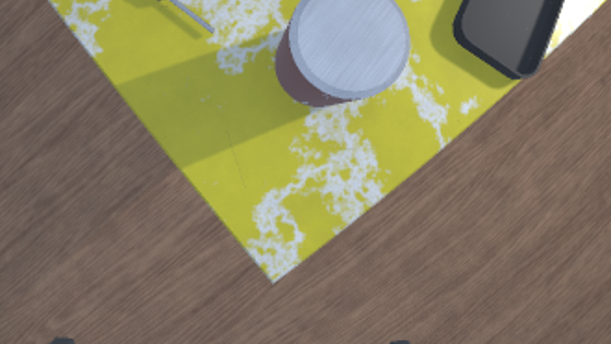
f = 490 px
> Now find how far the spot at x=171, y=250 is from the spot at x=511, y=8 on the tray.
0.895 meters.
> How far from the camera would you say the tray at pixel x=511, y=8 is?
0.383 meters.
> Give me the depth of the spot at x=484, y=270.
1.173 meters.
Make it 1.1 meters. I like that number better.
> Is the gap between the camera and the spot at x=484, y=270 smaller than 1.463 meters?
Yes.
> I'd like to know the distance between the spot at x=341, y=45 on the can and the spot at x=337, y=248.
0.903 meters.
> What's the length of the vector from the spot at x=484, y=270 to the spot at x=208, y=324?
0.691 meters.
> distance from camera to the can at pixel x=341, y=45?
0.249 meters.
